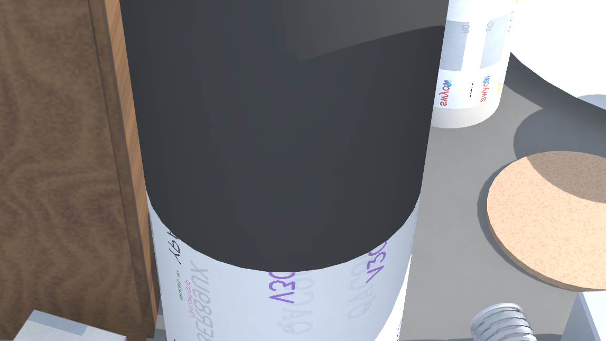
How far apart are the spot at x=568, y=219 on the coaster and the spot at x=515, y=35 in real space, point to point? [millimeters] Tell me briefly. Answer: Around 151mm, point to point.
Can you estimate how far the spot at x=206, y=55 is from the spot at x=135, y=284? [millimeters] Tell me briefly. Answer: Roughly 208mm in a straight line.
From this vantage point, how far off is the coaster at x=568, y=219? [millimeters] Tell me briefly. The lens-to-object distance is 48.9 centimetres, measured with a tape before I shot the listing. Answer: Based on your figure, 489mm.
